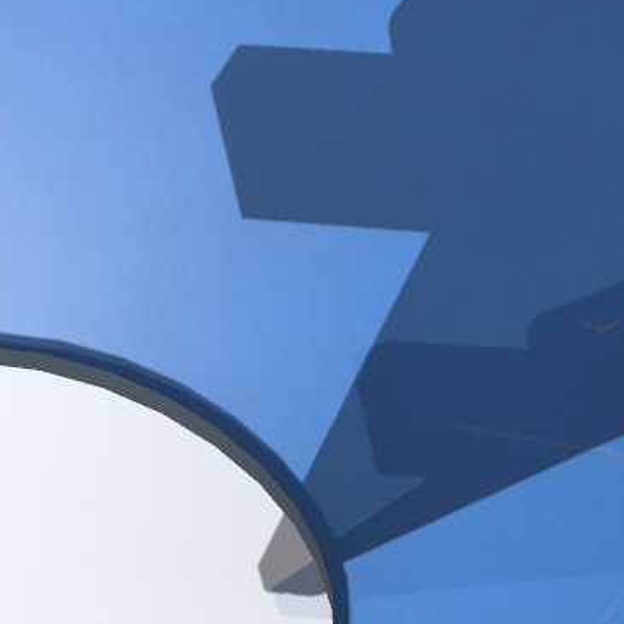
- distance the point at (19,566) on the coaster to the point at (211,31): 0.087 m
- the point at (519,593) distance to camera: 0.15 m
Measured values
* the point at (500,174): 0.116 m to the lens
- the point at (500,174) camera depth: 0.116 m
